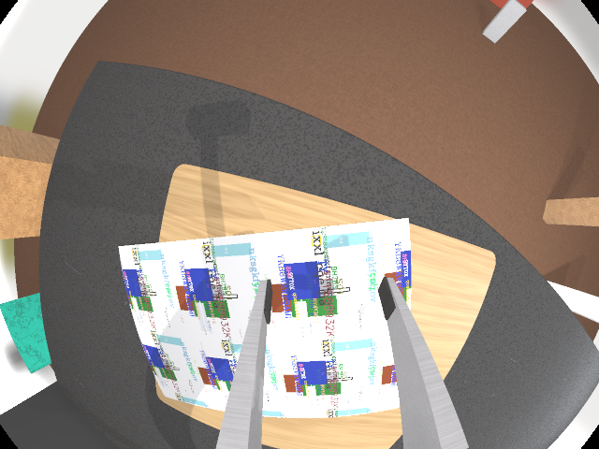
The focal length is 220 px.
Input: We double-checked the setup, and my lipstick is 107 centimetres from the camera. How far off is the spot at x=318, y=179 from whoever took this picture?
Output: 17 centimetres
